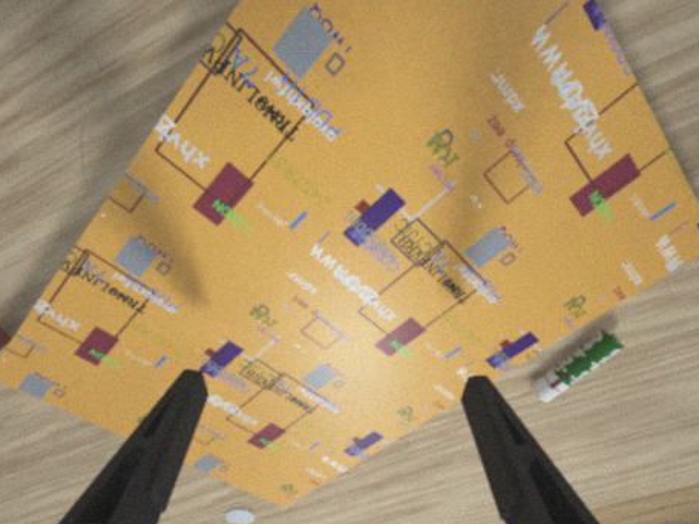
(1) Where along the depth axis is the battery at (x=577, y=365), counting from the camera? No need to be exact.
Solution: It's about 17 centimetres away.
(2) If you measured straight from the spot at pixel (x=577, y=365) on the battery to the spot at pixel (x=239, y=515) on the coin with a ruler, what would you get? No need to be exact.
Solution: That's roughly 23 centimetres.
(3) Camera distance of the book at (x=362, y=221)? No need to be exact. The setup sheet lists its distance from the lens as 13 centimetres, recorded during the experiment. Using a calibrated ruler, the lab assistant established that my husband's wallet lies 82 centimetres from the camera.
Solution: From what you told me, 13 centimetres.
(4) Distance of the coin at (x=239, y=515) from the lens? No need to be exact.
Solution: The camera is 25 centimetres from the coin at (x=239, y=515).
